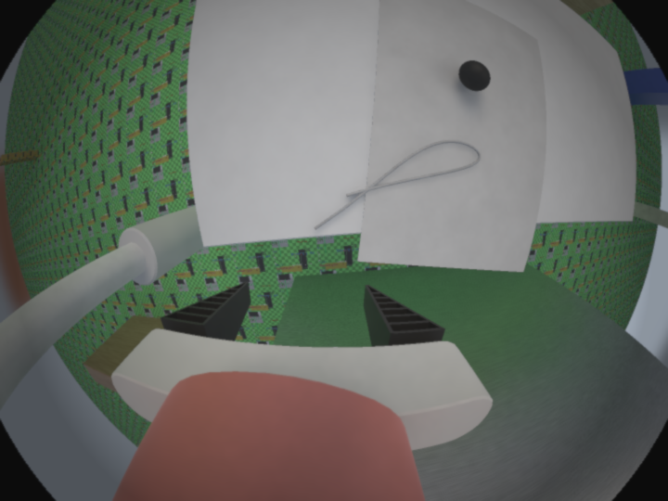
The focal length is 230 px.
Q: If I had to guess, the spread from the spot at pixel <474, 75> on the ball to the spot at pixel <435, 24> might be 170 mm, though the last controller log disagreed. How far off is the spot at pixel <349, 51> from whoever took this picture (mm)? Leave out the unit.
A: 197
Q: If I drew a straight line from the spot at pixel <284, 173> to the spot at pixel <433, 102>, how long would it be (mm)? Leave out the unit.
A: 193
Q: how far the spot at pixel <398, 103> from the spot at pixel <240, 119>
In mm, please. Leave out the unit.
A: 179
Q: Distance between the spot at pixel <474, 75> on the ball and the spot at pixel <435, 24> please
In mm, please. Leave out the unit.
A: 99
